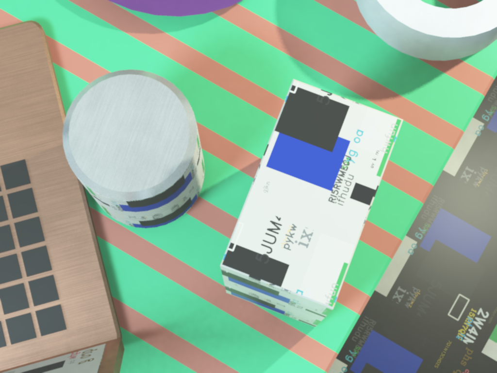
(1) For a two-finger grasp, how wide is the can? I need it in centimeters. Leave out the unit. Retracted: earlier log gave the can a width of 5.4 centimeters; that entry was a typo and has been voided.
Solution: 7.2
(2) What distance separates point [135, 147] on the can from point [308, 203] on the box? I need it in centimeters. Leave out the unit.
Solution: 10.8
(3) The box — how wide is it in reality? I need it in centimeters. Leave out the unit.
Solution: 6
